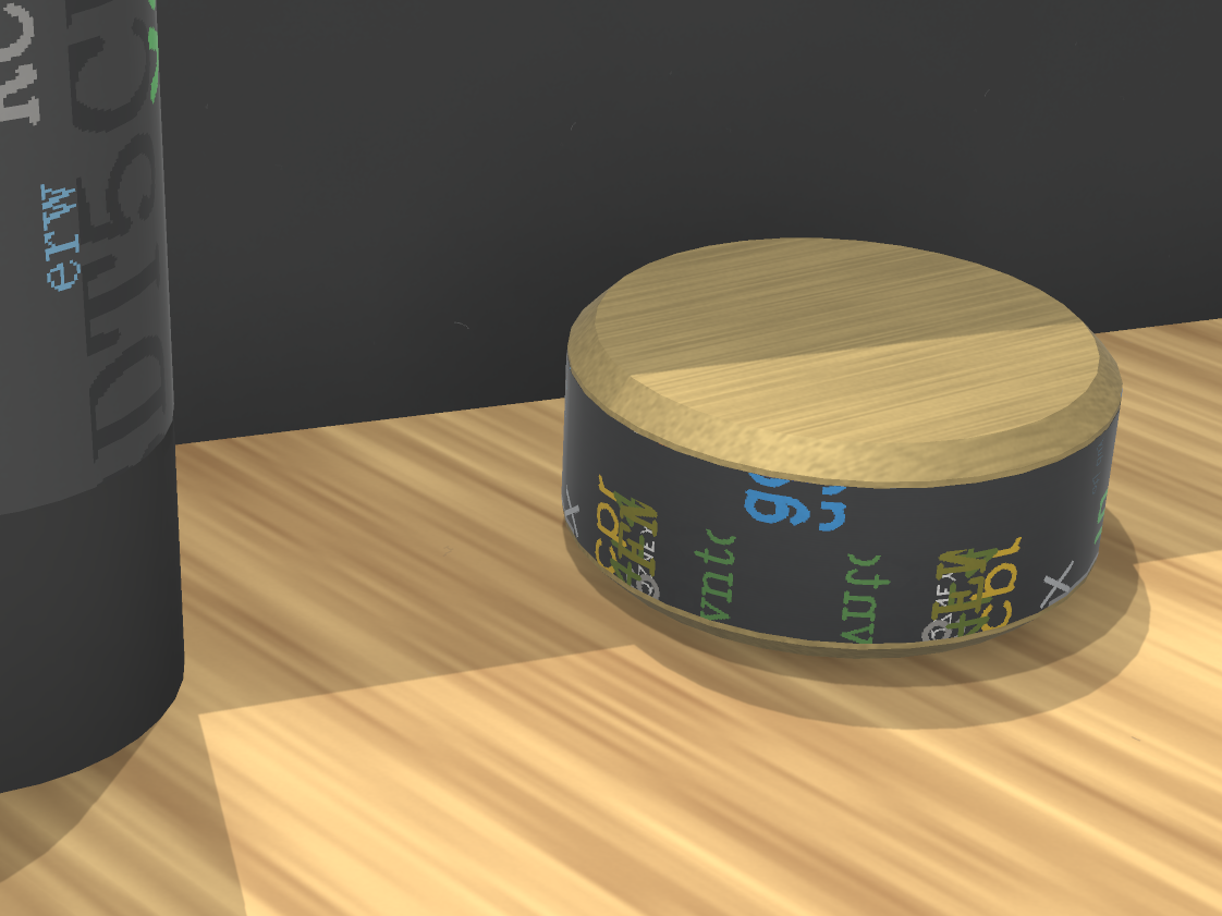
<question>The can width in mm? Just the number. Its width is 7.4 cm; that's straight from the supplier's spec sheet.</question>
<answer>74</answer>
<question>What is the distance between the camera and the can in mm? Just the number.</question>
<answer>305</answer>
